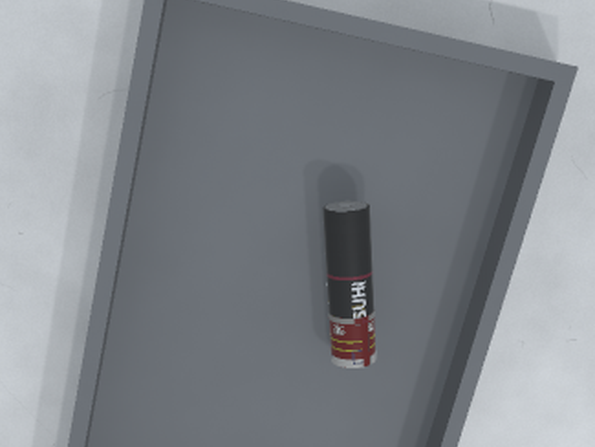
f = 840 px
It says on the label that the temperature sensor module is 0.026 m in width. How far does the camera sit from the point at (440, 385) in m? 0.361 m
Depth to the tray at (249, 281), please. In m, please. 0.343 m
